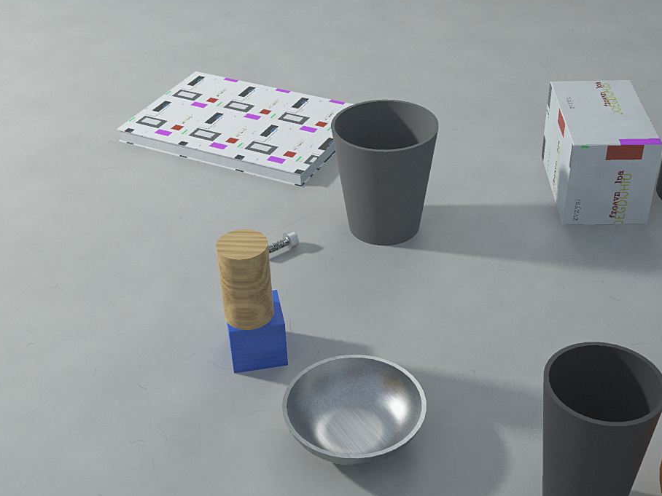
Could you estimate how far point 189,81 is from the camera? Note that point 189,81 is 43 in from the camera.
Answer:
43 in
